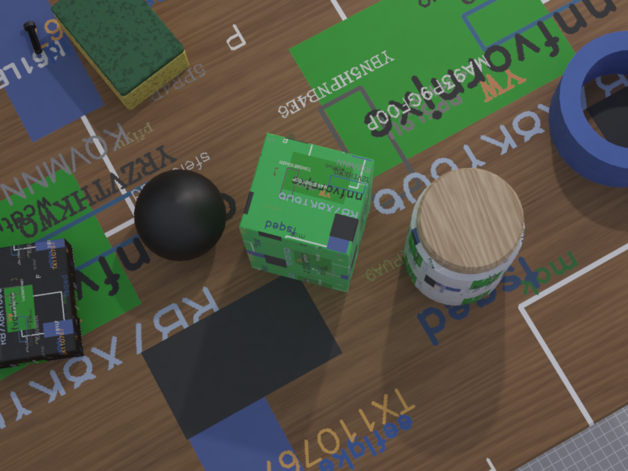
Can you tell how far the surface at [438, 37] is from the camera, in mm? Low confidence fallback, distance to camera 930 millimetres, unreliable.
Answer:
The surface at [438, 37] sits about 939 millimetres away.
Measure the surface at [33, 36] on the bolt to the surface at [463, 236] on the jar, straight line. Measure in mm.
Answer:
~384 millimetres
